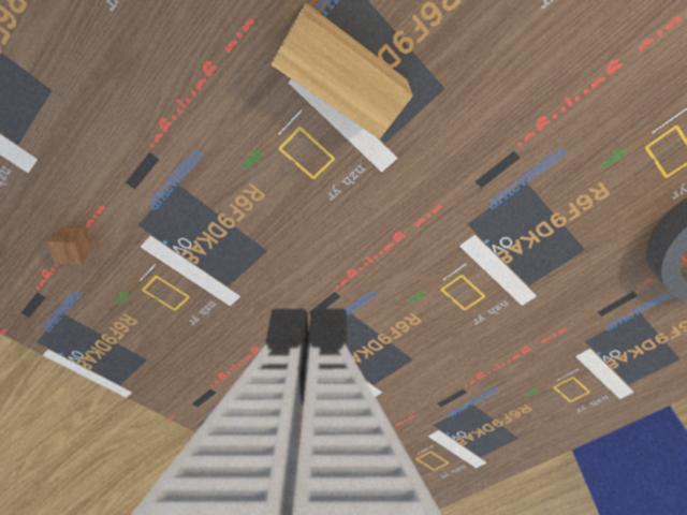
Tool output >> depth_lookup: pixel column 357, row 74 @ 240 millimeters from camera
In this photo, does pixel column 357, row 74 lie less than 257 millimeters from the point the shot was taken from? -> Yep.
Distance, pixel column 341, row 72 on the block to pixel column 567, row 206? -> Approx. 180 millimeters.
